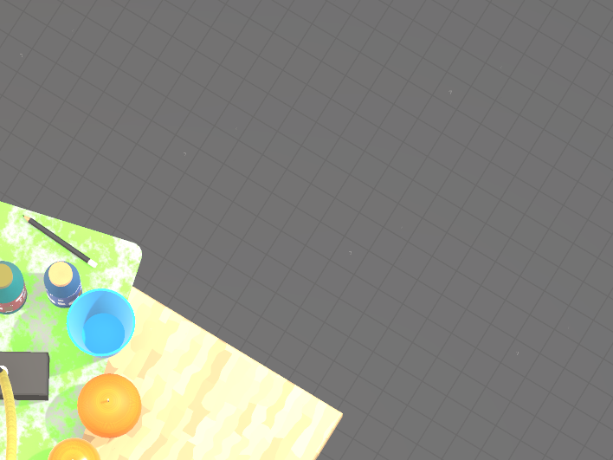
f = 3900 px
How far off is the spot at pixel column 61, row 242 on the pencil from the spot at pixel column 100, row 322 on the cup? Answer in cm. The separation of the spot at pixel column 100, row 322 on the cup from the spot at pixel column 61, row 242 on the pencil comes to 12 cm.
12

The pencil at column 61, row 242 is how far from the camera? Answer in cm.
515

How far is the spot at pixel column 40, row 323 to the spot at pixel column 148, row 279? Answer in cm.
100

